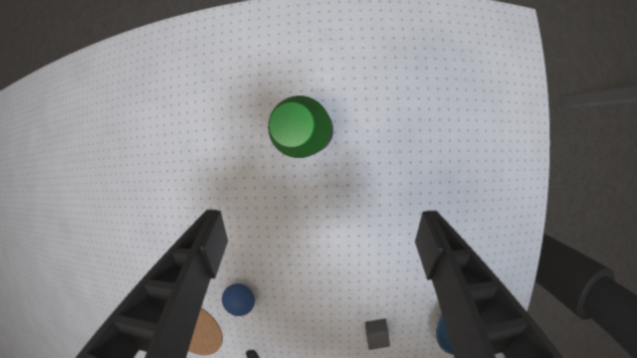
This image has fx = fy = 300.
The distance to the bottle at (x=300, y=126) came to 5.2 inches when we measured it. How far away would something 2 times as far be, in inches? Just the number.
10.4
